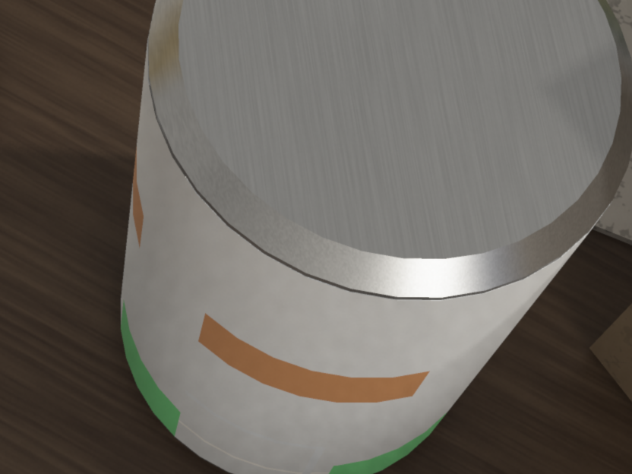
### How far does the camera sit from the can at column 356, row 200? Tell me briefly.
Maybe 199 millimetres.

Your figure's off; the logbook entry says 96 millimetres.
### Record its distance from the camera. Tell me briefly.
96 millimetres from the camera.

